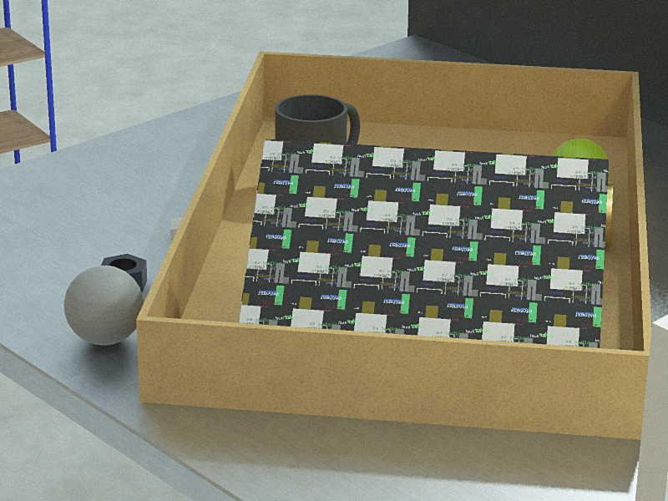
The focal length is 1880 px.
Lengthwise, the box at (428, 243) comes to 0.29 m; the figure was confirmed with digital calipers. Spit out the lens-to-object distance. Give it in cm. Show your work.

Real size ~ 29.0 cm (your figure)
Edge pixels: (251, 229), (603, 253)
Apparent size = sqrt((603 - 251)**2 + (253 - 229)**2) = 353 px
Distance from the camera = focal length * real size / apparent size = 1880 * 29.0 / 353 = 154.4 cm
